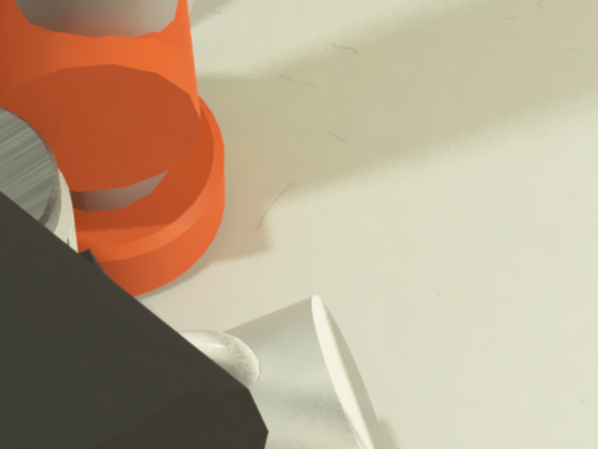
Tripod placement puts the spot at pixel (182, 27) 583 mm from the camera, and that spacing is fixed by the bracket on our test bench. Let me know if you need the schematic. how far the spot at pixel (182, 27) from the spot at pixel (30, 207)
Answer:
About 80 mm
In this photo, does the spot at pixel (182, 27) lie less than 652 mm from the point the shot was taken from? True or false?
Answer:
True
